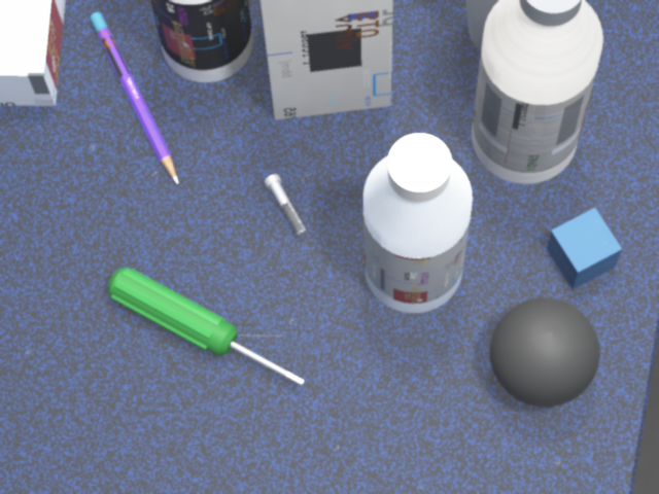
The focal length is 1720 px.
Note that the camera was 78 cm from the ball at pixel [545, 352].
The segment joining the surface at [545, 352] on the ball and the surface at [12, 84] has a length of 30 cm.
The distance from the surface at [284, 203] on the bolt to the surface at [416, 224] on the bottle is 12 cm.
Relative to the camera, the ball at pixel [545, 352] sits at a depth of 78 cm.
